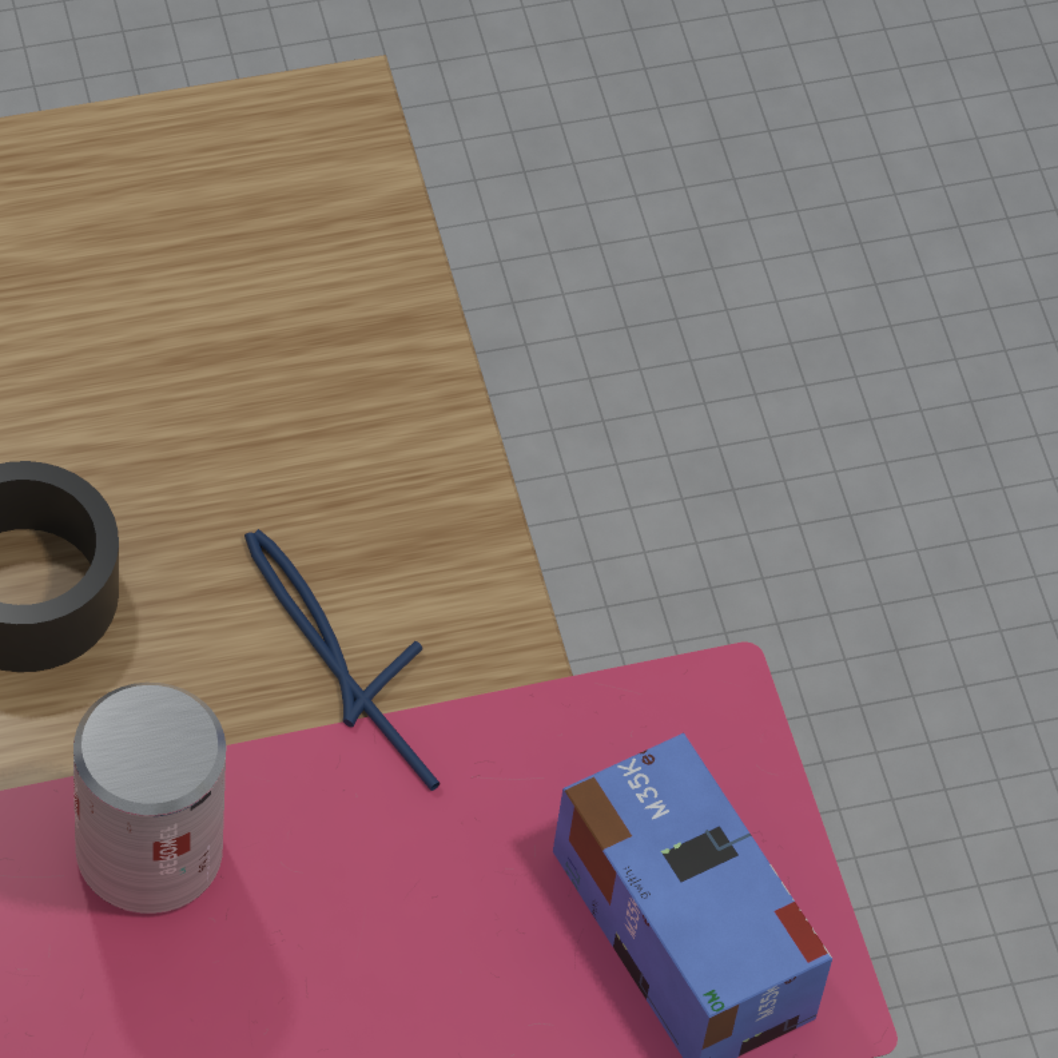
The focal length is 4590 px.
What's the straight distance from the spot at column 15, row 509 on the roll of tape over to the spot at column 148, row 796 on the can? 0.25 metres
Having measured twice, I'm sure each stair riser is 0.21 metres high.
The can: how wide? 0.07 metres
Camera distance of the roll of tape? 2.4 metres
